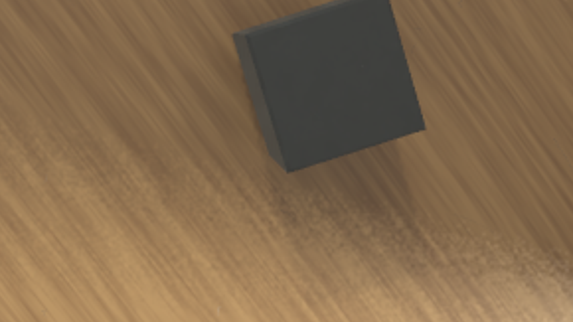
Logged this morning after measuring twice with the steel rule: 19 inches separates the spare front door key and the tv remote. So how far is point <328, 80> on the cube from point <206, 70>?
2 inches
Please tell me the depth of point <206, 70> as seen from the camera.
11.3 inches
